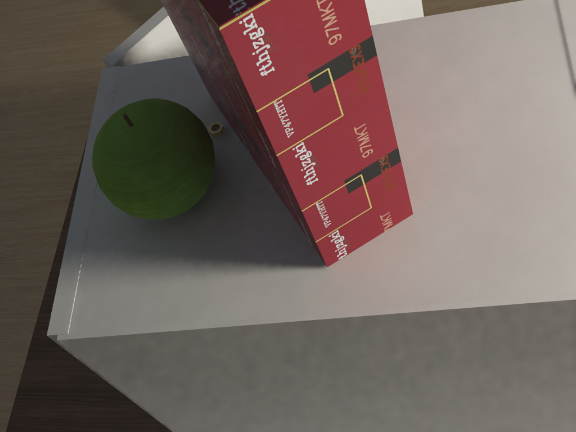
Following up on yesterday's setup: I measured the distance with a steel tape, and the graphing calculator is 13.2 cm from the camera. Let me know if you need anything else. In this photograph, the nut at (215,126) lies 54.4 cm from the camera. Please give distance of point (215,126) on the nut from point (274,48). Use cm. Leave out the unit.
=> 22.8
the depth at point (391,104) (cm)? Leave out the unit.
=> 51.8
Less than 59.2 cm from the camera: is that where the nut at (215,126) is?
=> Yes
